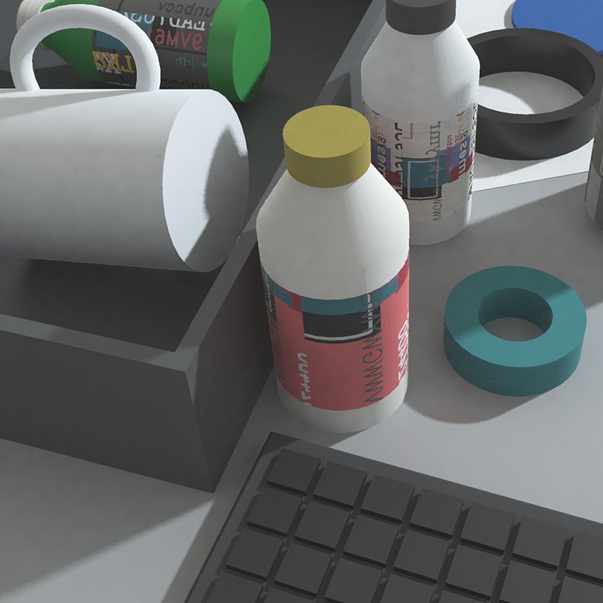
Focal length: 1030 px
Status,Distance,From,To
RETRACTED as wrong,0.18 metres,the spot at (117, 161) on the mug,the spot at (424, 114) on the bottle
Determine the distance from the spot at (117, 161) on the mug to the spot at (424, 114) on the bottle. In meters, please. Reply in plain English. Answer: 0.134 metres
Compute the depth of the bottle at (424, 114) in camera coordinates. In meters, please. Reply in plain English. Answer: 0.448 metres from the camera.
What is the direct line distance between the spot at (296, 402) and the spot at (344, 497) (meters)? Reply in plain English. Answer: Roughly 0.054 metres.
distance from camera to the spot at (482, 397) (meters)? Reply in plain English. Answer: Somewhere near 0.435 metres.
